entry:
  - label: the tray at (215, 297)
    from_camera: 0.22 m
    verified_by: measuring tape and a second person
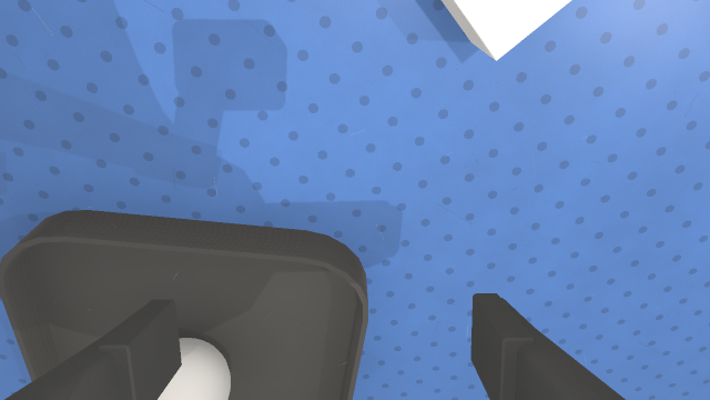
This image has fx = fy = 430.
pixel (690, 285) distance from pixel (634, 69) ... 0.13 m
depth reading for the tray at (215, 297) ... 0.22 m
